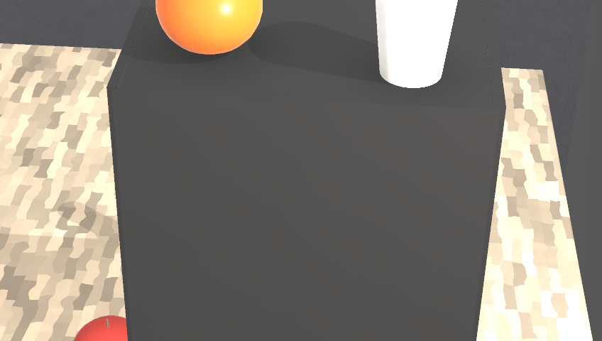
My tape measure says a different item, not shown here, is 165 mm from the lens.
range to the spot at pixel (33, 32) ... 3933 mm.
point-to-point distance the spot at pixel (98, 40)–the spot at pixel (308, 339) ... 3019 mm.
